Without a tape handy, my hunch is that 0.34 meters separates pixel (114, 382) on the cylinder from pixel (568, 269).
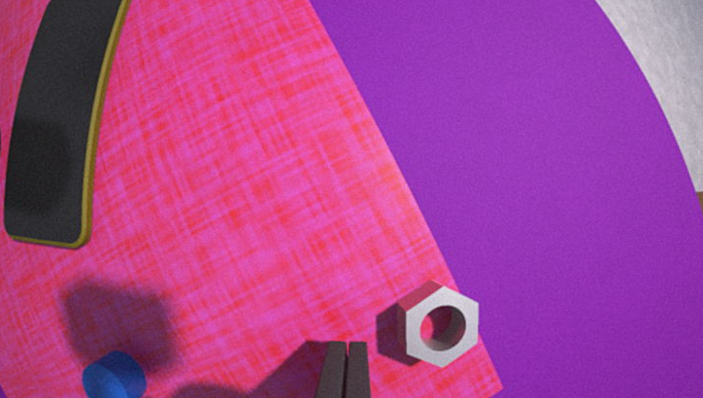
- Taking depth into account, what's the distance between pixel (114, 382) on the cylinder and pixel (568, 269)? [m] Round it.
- About 0.24 meters
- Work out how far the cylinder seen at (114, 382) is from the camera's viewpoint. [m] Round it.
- About 0.11 meters
